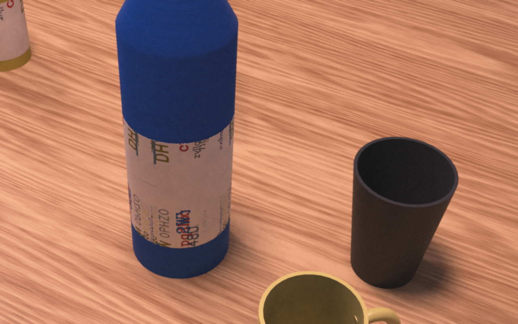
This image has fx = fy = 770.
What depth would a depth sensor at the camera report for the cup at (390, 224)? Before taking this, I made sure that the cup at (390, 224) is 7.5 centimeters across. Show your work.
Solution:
Physical span ~ 7.5 cm (from the question)
Edge pixels: (352, 191), (435, 231)
Span in the image = sqrt((435 - 352)**2 + (231 - 191)**2) = 92 px
Depth = focal length * physical span / span in the image = 770 * 7.5 / 92 = 62.8 cm
